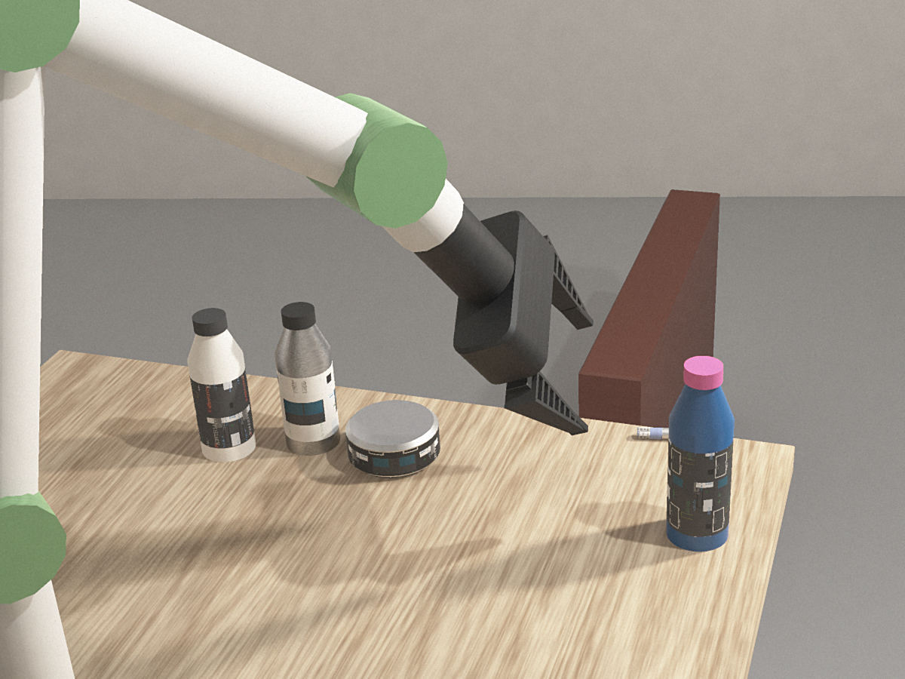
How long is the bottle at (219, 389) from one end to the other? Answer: I'd put the bottle at (219, 389) at 15 cm.
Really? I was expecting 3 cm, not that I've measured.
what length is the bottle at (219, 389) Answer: About 15 cm, I think.
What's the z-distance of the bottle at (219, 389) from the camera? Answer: Roughly 125 cm from the viewpoint.
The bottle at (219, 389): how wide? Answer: 5 cm, roughly.
